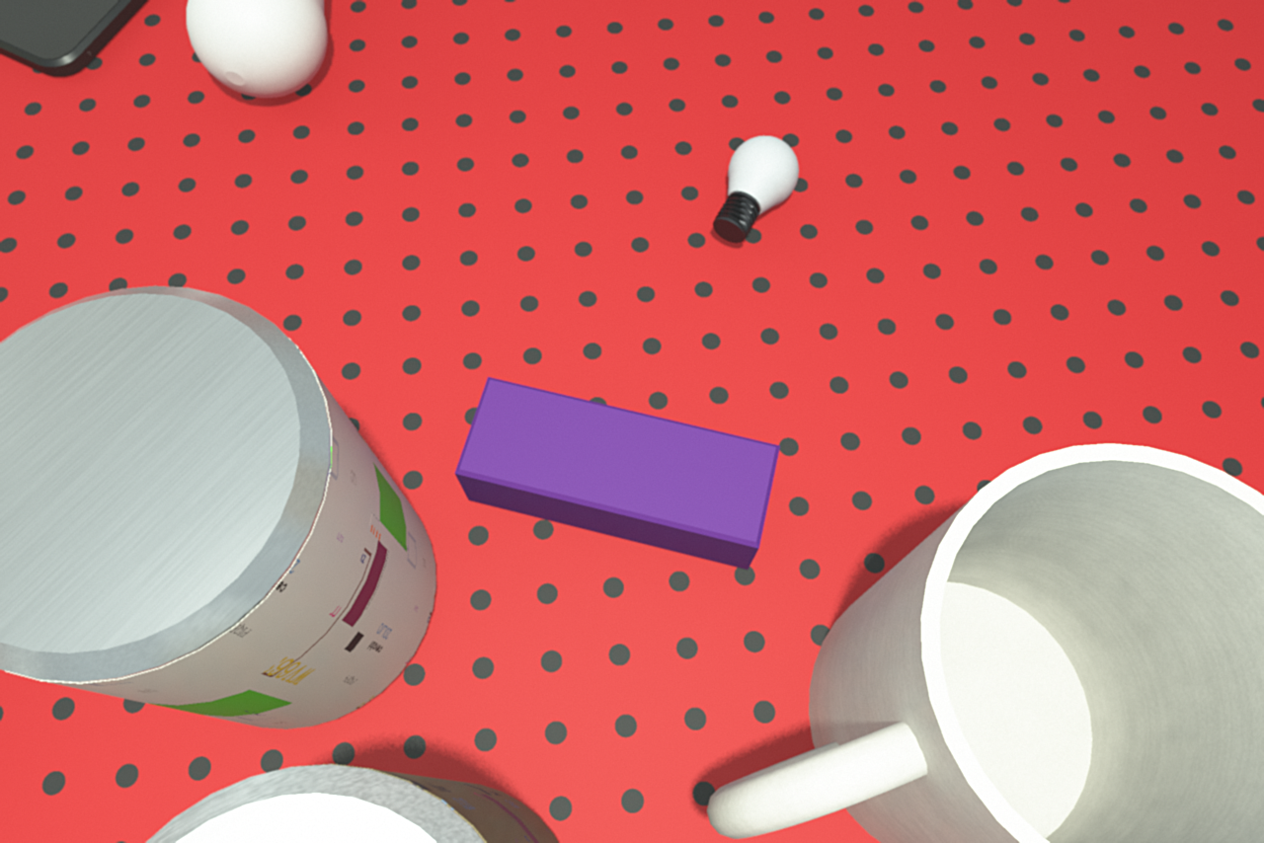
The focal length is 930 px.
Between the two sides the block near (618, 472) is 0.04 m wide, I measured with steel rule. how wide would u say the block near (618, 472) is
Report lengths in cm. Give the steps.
Actual span ≈ 4.0 cm (your figure)
Answer: 4.0 cm
